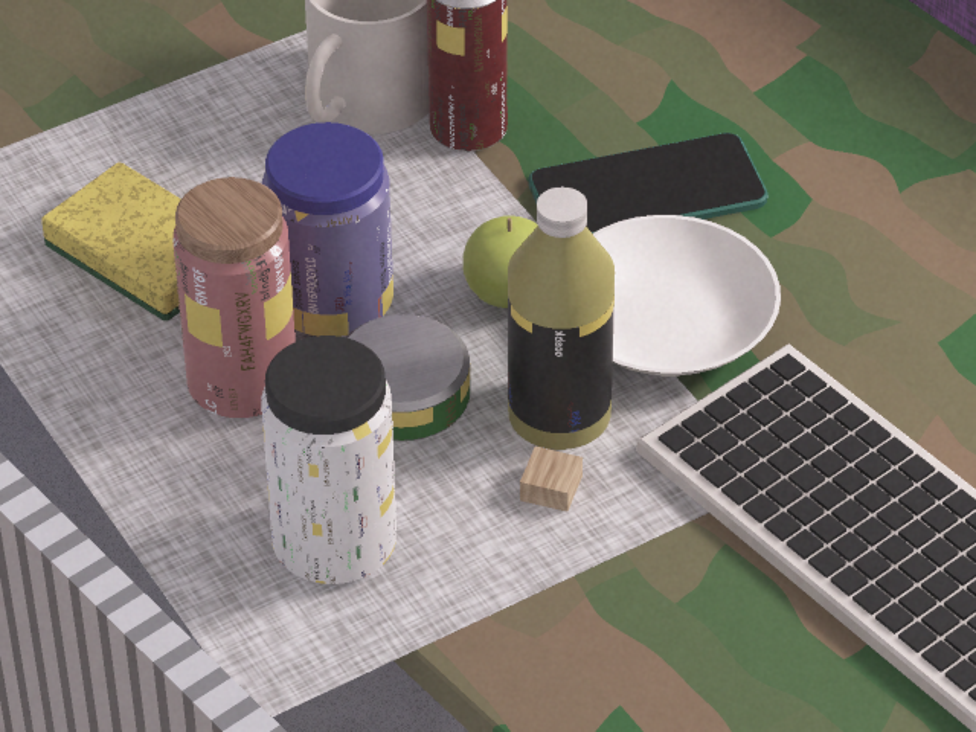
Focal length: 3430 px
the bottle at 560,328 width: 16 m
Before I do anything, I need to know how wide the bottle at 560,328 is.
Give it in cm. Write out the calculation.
16 m can't be right, so I'll go by the picture.
Distance from the camera ≈ 207.4 cm
Endpoints: (508, 318), (613, 318)
Apparent span = 613 - 508 = 105 px
True span = distance from the camera · apparent span / focal length = 207.4 · 105 / 3430 = 6.3 cm
